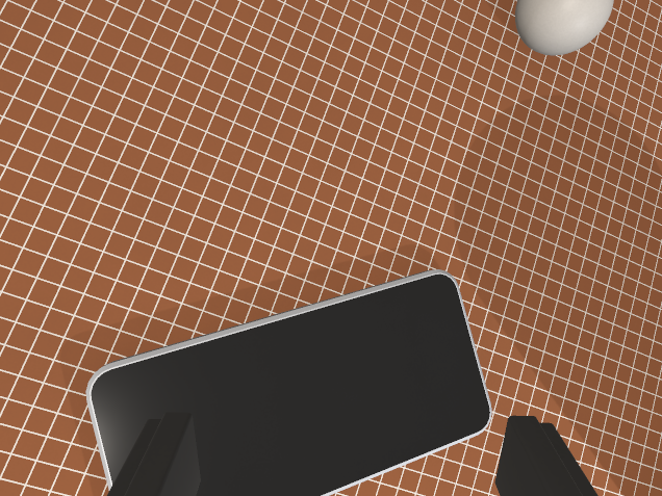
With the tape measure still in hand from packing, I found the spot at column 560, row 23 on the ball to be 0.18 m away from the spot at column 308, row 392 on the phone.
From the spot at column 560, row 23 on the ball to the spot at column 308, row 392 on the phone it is 0.18 m.
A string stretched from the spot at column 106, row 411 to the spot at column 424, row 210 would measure 0.142 m.
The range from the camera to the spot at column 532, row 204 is 0.205 m.
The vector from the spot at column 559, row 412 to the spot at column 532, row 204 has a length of 0.094 m.
